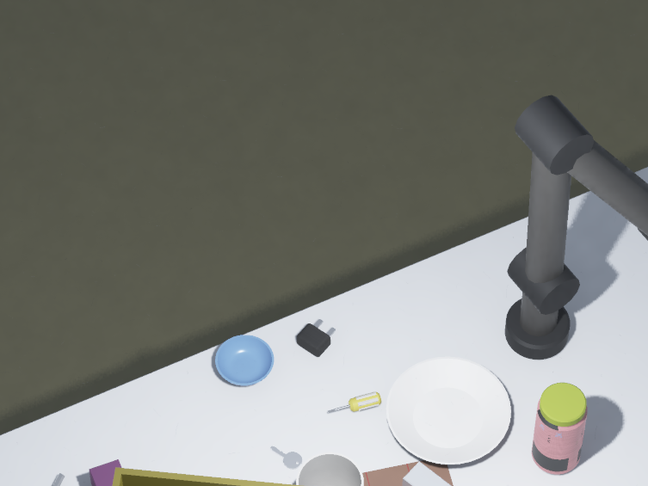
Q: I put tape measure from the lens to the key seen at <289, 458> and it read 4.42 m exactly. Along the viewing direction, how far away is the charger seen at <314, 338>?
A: about 4.52 m
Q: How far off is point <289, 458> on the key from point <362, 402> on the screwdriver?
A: about 0.16 m
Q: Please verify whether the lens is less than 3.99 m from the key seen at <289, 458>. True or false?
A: false
